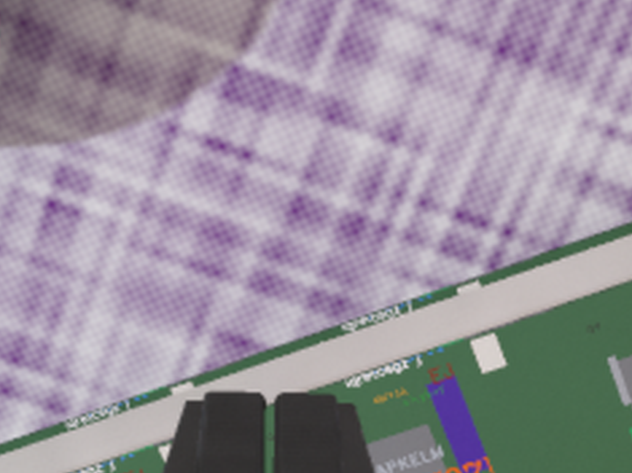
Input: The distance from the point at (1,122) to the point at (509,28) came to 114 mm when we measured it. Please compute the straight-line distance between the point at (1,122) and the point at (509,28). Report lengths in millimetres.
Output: 114
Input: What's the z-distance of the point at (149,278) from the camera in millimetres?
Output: 320
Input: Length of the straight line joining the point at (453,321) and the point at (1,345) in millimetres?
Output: 107
